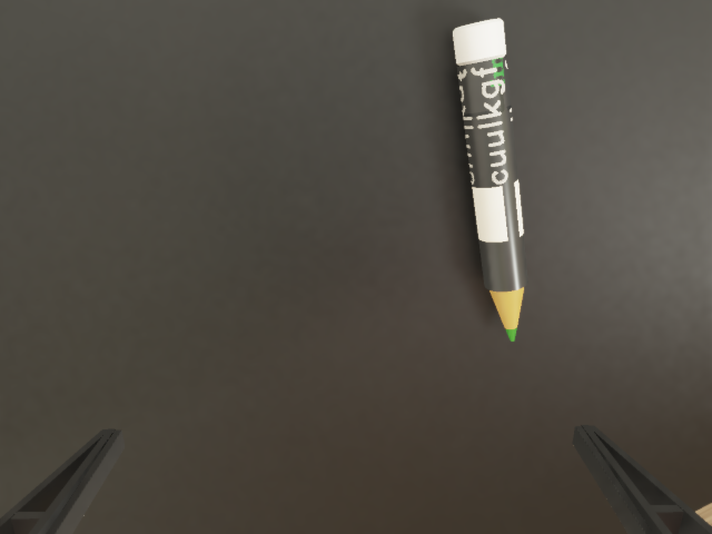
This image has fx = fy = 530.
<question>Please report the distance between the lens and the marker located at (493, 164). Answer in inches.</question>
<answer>roughly 7.8 in</answer>
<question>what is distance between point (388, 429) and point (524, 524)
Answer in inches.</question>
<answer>roughly 3.7 in</answer>
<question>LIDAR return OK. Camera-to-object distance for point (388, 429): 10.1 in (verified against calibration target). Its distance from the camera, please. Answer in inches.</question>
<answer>10.1 in</answer>
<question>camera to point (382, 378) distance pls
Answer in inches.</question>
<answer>roughly 9.7 in</answer>
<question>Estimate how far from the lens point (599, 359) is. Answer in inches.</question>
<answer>roughly 9.7 in</answer>
